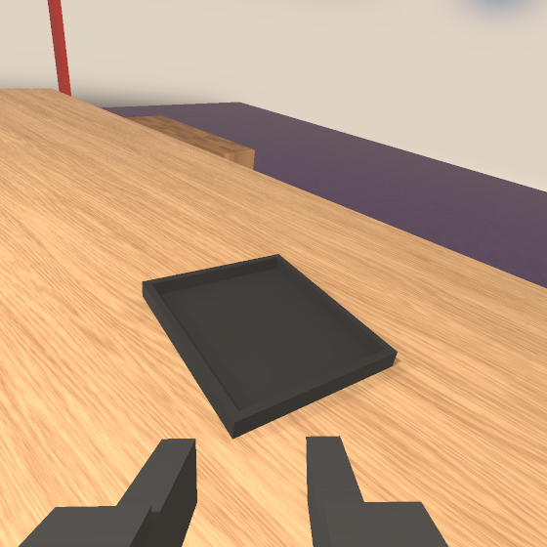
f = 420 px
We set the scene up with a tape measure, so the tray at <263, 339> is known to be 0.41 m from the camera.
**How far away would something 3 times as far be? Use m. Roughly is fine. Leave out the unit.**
1.23

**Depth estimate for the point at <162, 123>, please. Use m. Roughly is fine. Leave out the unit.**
2.58

